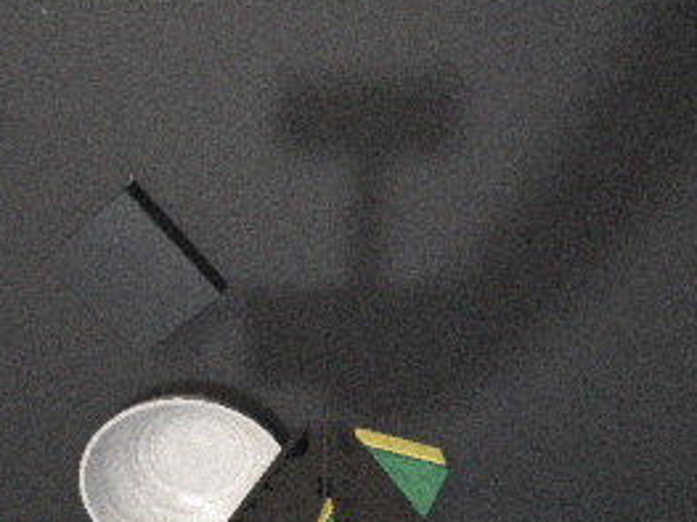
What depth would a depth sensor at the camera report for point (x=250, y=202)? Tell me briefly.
Approximately 14.7 inches.
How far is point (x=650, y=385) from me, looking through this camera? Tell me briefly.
That's 17.1 inches.
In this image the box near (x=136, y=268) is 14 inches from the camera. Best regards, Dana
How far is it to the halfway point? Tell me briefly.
That comes to 7 inches.
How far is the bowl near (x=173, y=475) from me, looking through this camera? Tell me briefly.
Depth: 16.7 inches.
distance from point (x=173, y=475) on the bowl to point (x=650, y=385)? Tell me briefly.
I get 13.1 inches.
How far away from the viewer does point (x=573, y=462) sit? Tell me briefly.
Depth: 17.7 inches.
